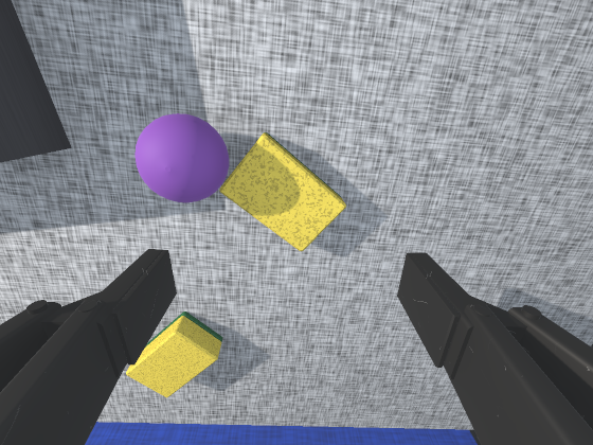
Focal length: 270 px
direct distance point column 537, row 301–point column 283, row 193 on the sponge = 13.2 in
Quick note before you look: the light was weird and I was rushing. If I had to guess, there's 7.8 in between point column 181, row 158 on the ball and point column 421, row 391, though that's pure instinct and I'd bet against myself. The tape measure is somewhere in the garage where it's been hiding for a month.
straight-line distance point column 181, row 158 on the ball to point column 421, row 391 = 16.9 in
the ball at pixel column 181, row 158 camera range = 6.8 in
